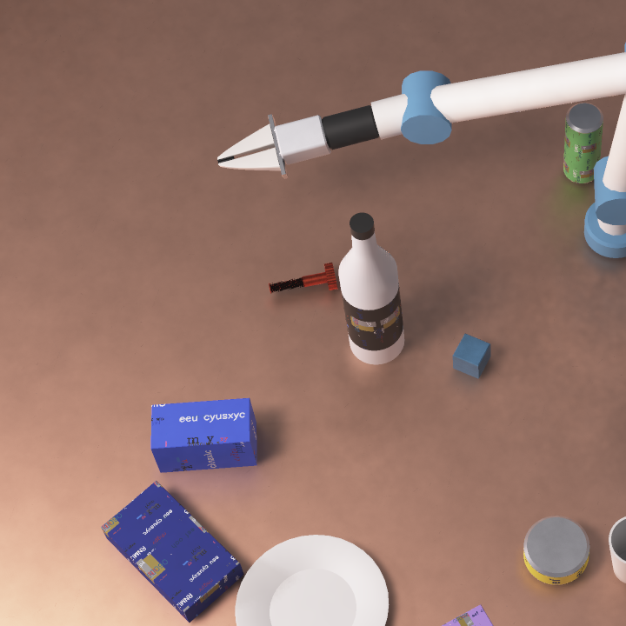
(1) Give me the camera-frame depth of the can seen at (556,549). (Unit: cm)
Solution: 226
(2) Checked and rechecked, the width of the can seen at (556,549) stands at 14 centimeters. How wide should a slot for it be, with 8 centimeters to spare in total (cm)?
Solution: 22
